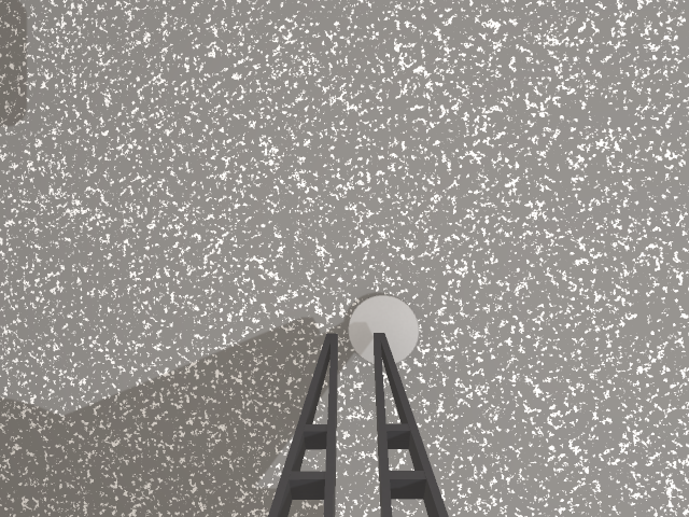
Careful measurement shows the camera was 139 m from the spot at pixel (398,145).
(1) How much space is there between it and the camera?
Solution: I think there's been a mix-up: it looks like 139 mm, not 139 m.
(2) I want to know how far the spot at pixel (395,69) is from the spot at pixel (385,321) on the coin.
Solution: ~67 mm
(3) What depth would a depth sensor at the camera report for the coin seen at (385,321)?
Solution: ~138 mm
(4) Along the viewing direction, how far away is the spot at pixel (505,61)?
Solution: ~135 mm
